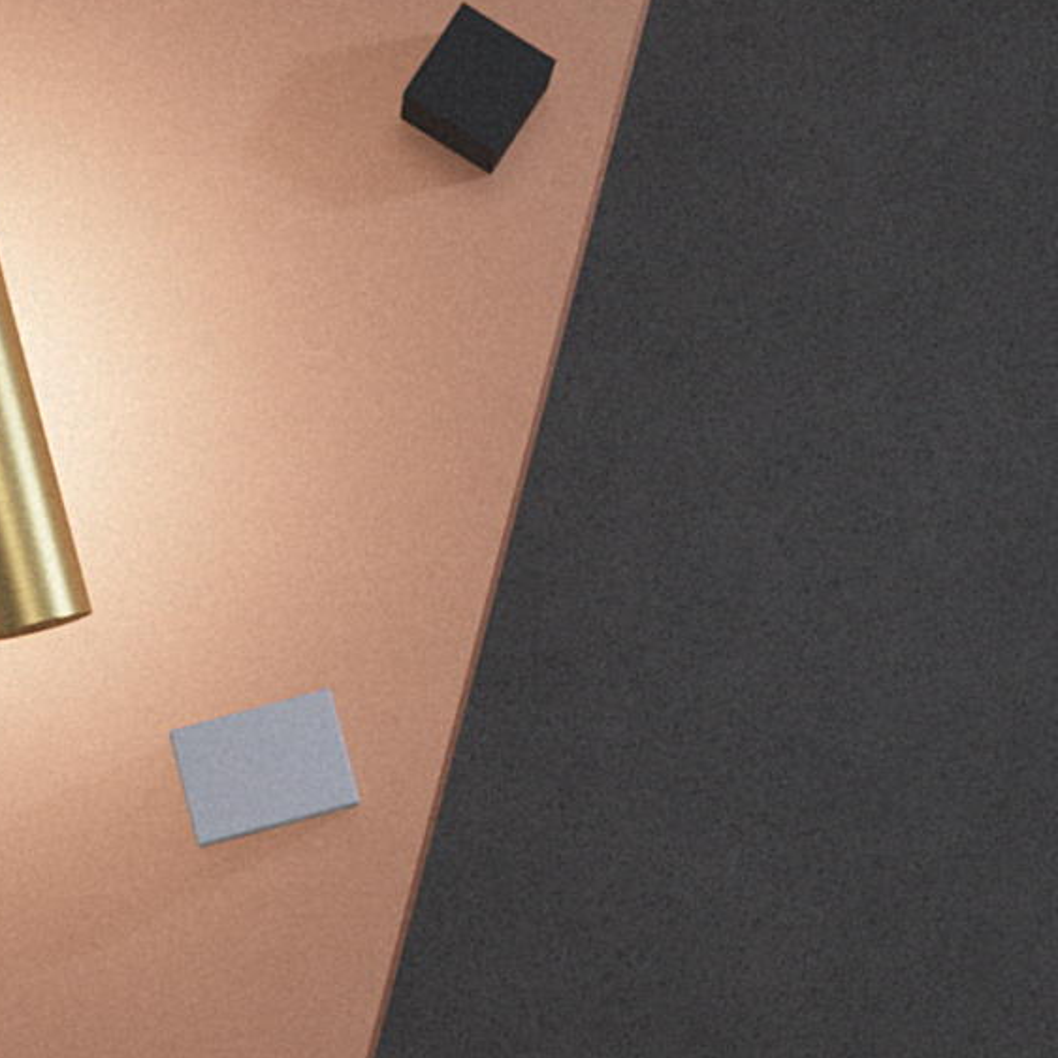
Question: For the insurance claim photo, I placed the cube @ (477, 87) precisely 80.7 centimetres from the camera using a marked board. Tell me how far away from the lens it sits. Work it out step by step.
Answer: Distance from the camera: about 80.7 cm (your figure)
No estimate is needed, so the answer is 80.7 cm.
